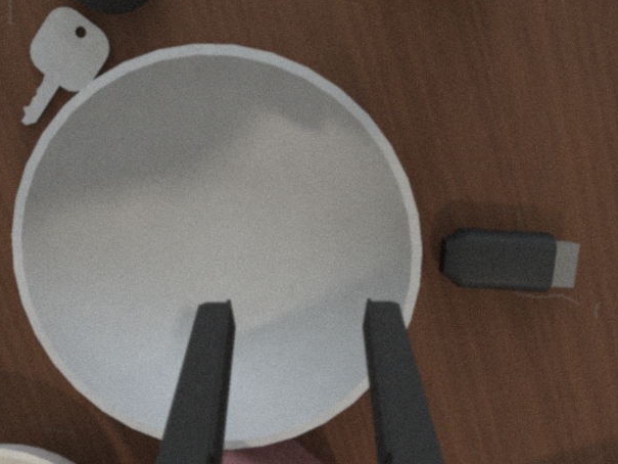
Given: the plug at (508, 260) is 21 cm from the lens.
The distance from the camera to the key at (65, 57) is 21.6 cm.
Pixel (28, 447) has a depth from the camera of 22.4 cm.
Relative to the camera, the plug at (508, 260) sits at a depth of 21 cm.
